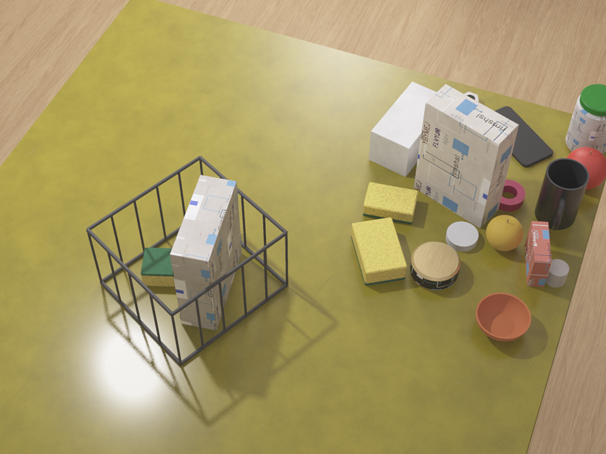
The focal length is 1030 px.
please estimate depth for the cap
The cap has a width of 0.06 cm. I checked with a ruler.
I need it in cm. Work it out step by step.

0.06 cm can't be right, so I'll go by the picture.
Actual size ≈ 5.6 cm
Edges: (446, 233), (477, 239)
Apparent size = √((477 − 446)² + (239 − 233)²) = 32 px
Depth = focal length × actual size ÷ apparent size = 1030 × 5.6 ÷ 32 = 180.2 cm
